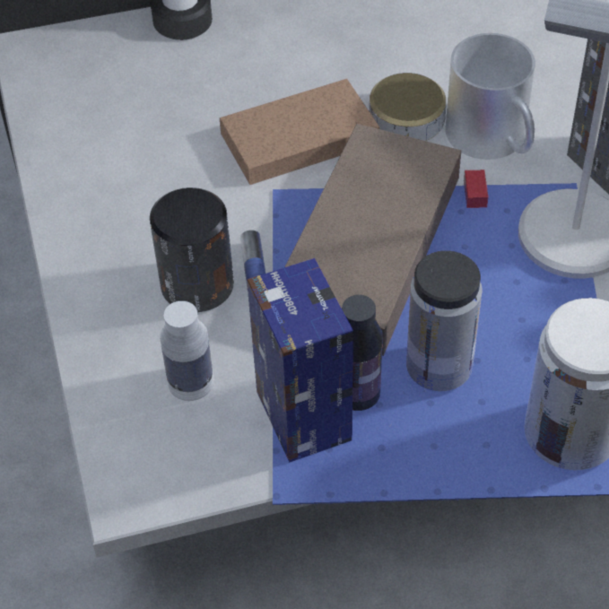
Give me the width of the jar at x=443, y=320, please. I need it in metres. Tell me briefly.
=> 0.06 meters or so.
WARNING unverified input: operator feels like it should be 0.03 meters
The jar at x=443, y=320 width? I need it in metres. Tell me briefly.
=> 0.06 meters wide.
